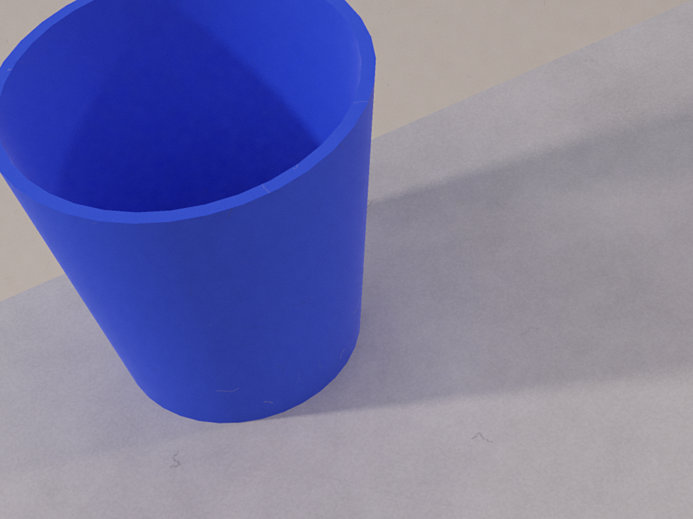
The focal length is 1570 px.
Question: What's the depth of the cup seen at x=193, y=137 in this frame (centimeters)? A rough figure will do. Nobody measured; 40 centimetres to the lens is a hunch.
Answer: Approx. 38 centimetres

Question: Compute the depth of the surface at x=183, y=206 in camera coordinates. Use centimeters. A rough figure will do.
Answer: Approx. 39 centimetres

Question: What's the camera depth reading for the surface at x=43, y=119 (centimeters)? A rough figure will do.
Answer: Approx. 35 centimetres

